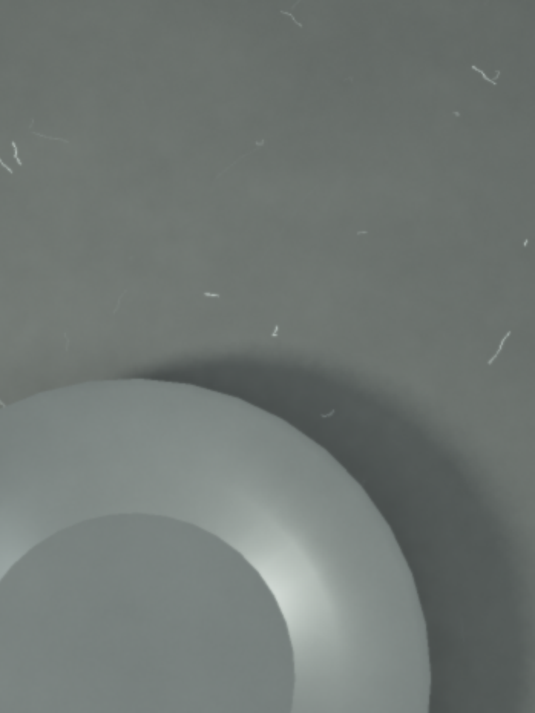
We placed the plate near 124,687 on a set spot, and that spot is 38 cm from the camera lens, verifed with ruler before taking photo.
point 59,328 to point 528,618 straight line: 19.6 cm
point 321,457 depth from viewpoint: 39.1 cm
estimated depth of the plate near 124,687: 38 cm
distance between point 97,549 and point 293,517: 6.8 cm
